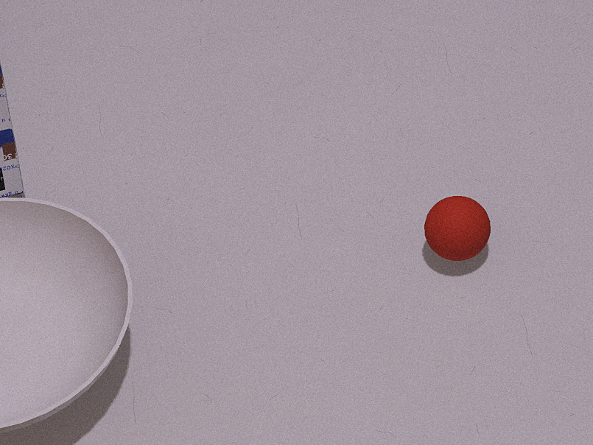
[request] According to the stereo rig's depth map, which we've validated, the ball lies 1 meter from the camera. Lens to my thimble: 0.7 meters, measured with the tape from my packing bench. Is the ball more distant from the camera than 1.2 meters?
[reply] nope
